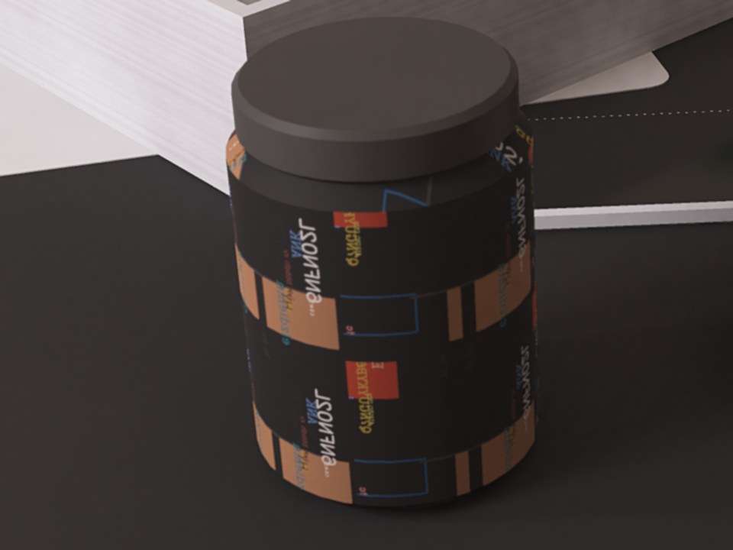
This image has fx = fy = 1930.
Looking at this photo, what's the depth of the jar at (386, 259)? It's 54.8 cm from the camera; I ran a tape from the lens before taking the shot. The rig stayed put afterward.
54.8 cm.
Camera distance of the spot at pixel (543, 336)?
Roughly 68.3 cm.
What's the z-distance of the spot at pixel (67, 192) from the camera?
Roughly 80.4 cm.
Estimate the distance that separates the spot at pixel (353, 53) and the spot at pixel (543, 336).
Roughly 15.1 cm.
